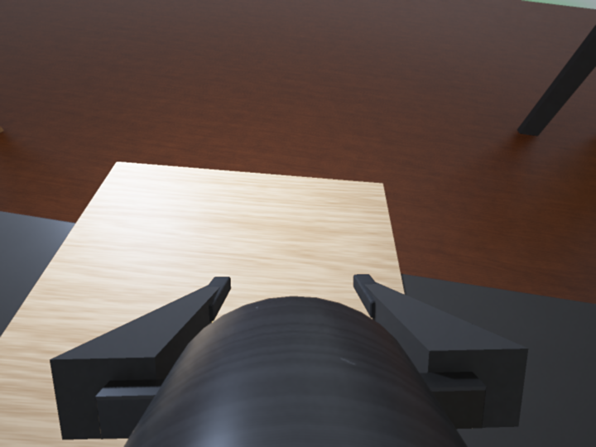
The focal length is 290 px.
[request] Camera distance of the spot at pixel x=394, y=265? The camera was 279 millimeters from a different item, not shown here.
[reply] 322 millimeters
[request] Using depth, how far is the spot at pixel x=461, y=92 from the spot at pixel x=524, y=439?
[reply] 2140 millimeters
